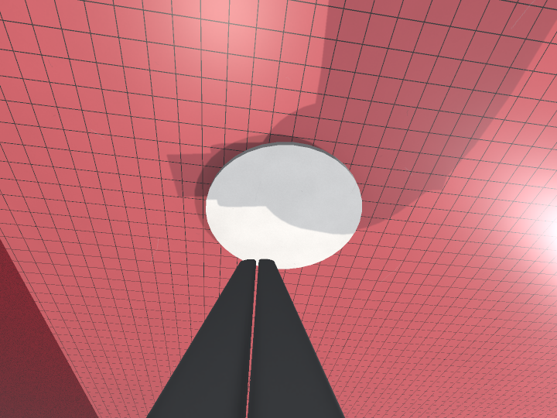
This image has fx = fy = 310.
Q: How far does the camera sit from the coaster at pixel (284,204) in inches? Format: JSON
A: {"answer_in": 7.3}
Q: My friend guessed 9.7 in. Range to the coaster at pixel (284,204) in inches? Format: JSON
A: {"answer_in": 7.3}
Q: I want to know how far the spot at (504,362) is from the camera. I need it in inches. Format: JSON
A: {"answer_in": 12.4}
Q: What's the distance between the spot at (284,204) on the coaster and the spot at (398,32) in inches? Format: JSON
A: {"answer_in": 4.1}
